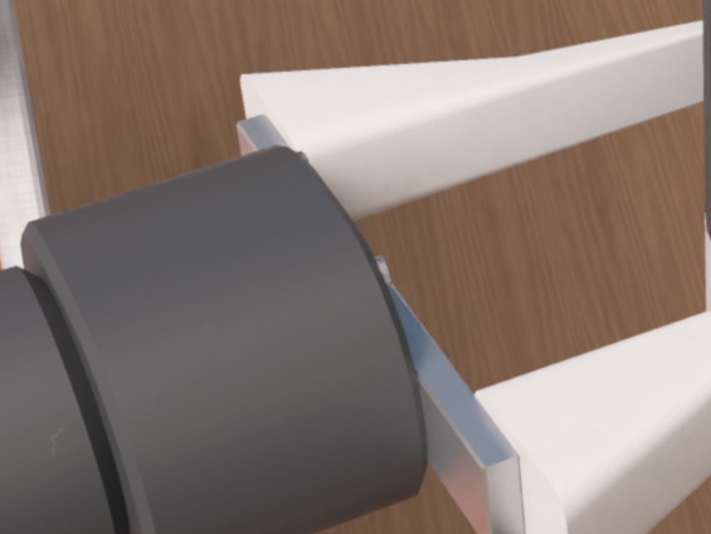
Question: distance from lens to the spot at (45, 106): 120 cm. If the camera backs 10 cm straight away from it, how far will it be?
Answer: 130 cm

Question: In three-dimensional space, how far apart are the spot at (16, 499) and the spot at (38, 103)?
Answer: Approx. 99.6 cm

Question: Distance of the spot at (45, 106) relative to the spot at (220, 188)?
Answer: Approx. 97.8 cm

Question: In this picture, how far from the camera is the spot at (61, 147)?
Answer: Approx. 119.2 cm

